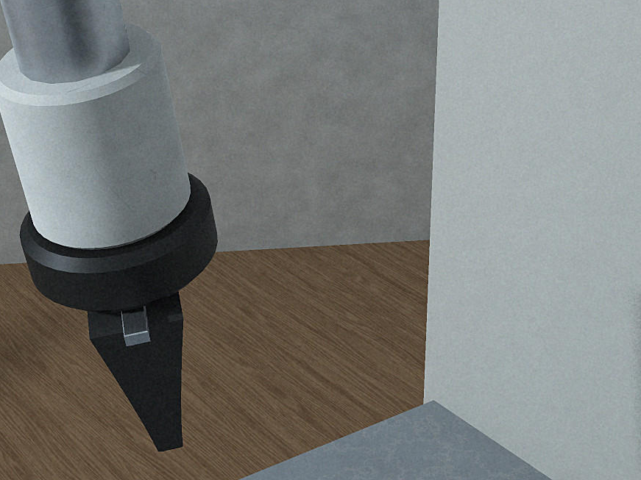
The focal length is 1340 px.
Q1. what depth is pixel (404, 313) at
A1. Close to 2714 mm.

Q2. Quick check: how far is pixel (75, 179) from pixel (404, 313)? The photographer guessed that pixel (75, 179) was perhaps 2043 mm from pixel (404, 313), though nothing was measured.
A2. I'd say 2200 mm.

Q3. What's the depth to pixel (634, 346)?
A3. 848 mm or so.

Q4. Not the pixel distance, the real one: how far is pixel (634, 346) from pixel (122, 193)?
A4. It comes to 422 mm.

